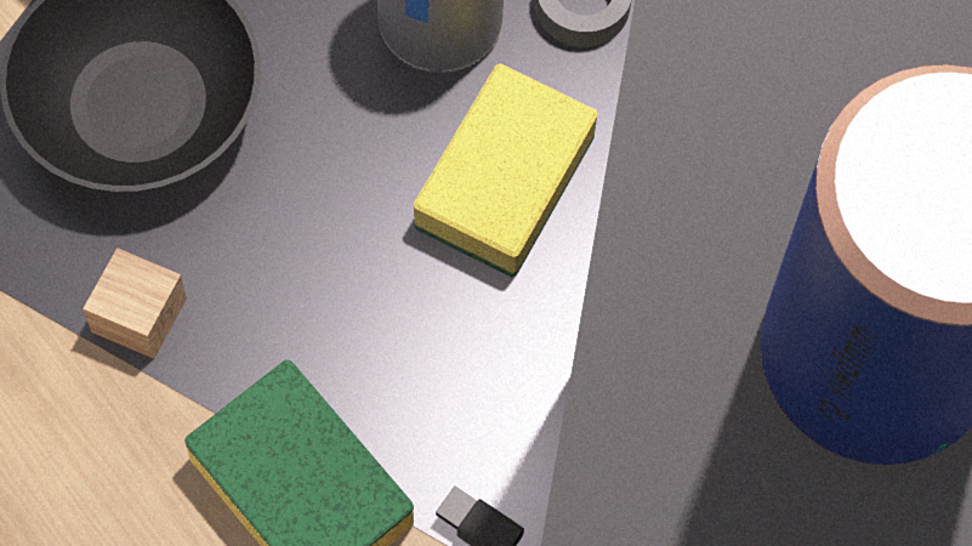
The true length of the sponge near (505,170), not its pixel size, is 0.1 m.
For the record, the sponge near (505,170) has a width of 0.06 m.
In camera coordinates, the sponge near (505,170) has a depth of 1.2 m.
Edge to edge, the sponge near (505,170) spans 0.06 m.
